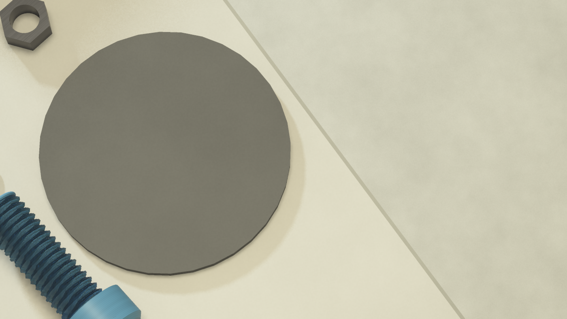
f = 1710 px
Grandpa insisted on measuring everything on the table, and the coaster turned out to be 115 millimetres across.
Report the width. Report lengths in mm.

115 millimetres

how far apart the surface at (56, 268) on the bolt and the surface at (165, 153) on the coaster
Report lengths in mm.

about 77 millimetres

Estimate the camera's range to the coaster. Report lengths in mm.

about 783 millimetres

